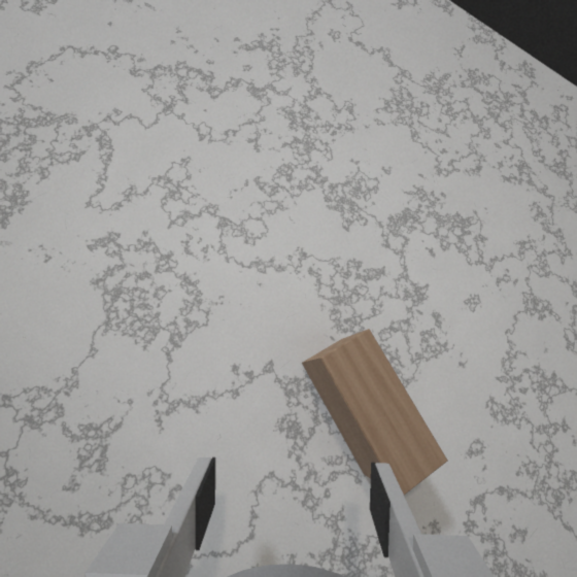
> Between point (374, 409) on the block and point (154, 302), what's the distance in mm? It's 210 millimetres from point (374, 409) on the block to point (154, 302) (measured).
According to the information above, 210 millimetres.
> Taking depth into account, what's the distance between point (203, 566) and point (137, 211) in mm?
I get 309 millimetres.
